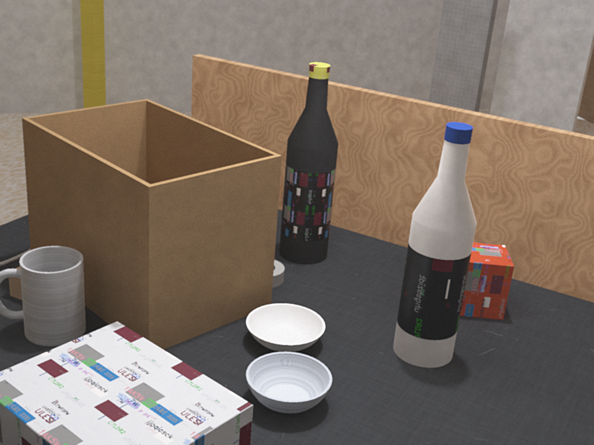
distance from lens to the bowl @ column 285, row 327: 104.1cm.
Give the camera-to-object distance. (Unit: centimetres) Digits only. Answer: 104.1
